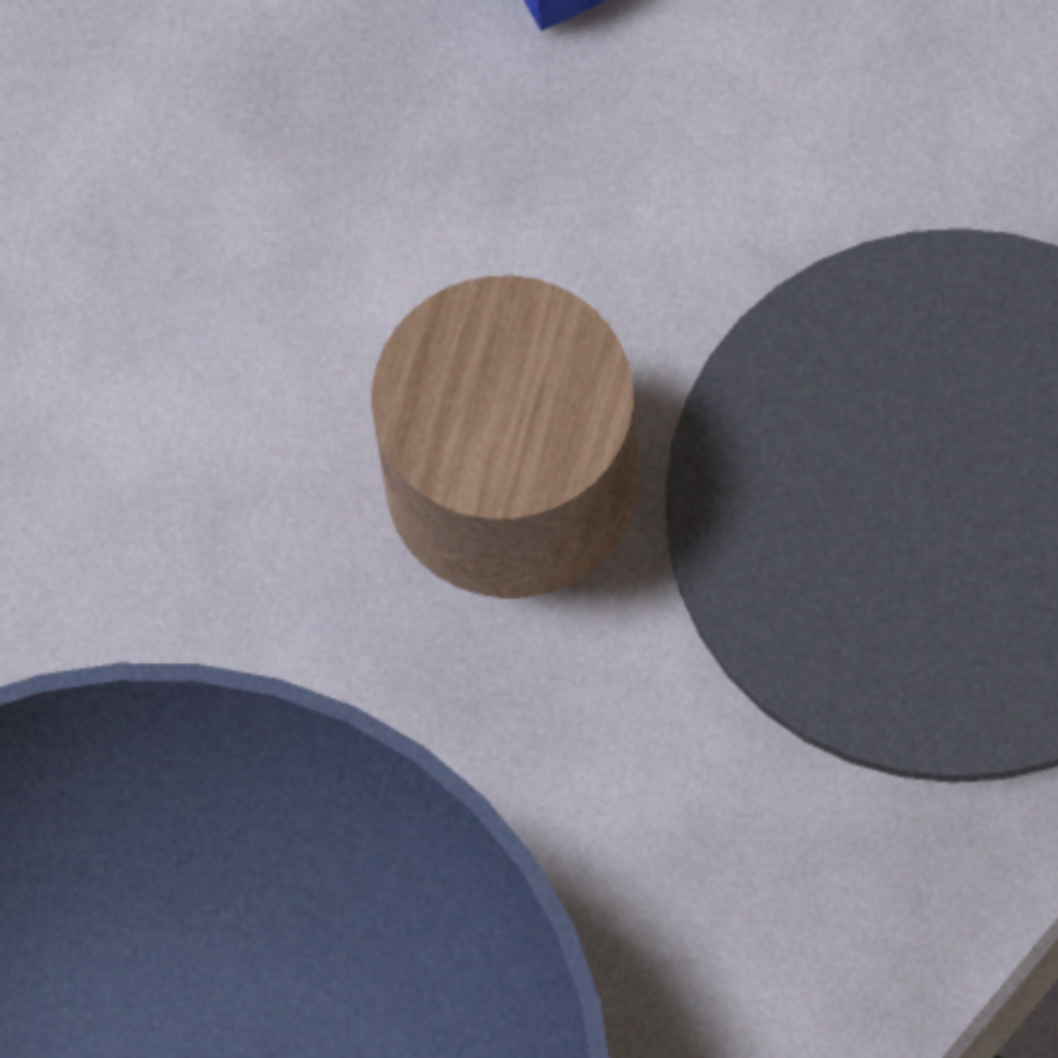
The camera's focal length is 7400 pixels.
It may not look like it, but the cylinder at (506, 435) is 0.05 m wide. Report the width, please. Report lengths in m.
0.05

